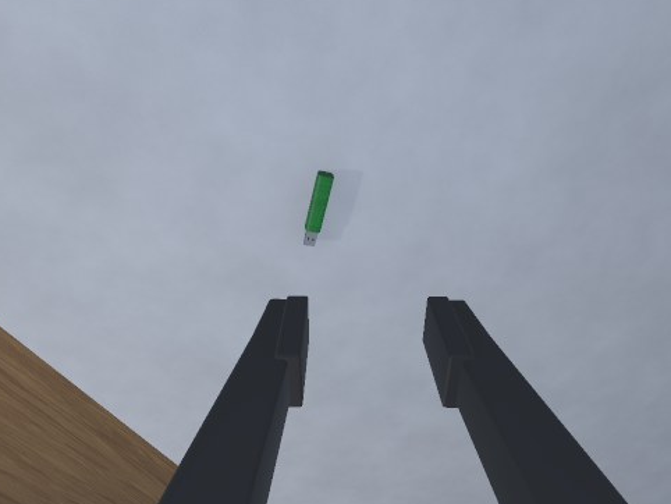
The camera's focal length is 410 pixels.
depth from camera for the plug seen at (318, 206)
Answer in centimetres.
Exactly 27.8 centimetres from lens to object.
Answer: 27.8
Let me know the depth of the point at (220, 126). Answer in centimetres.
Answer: 25.4
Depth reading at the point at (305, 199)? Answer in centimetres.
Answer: 28.6
